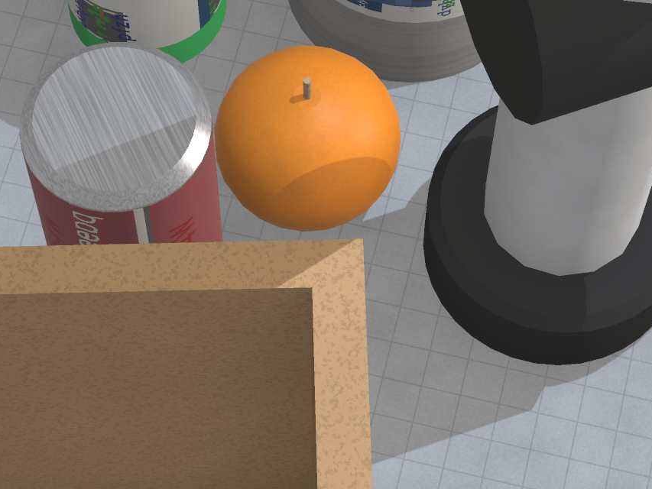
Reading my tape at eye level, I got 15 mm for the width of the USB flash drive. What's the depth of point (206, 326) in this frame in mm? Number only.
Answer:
537
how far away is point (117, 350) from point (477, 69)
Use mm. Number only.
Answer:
236
